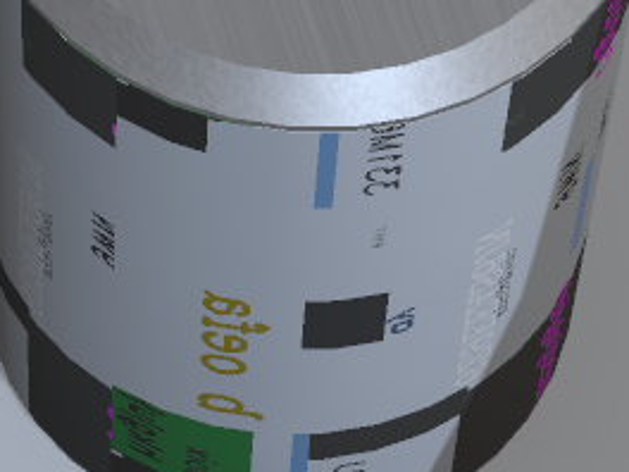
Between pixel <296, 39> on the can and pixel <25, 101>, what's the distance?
1.6 inches
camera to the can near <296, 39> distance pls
20.1 inches
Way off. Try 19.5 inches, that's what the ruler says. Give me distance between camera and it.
19.5 inches
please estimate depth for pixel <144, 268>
20.9 inches
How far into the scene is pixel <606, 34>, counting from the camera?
20.2 inches
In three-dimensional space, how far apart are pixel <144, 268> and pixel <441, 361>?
1.6 inches
